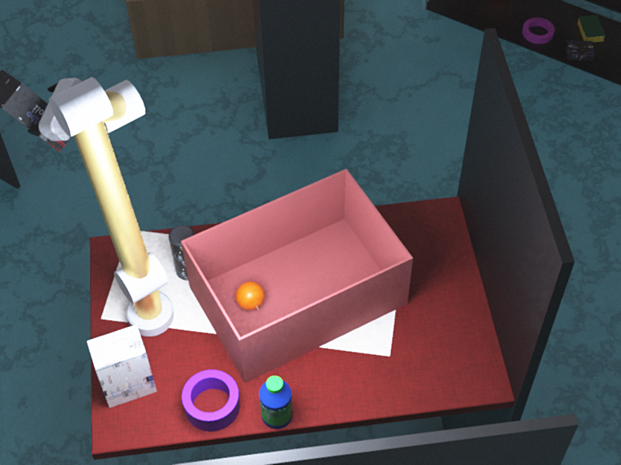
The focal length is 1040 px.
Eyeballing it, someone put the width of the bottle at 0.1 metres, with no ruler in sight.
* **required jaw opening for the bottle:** 0.06 metres
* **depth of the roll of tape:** 2.05 metres
